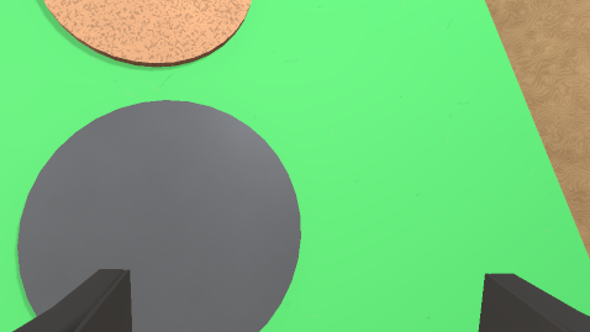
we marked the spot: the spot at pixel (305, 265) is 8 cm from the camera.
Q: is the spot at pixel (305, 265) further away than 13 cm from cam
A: No.
